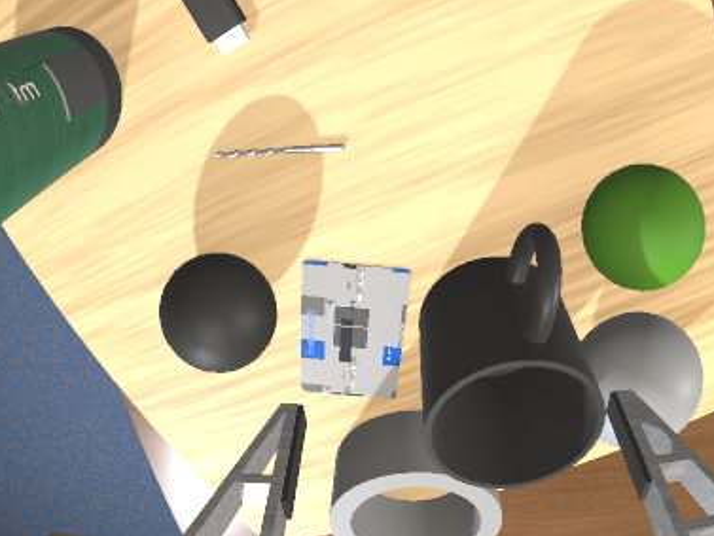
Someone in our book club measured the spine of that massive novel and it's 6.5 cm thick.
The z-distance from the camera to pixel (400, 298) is 28.9 cm.
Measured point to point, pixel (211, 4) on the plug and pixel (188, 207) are 9.9 cm apart.
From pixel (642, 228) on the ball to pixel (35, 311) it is 142 cm.
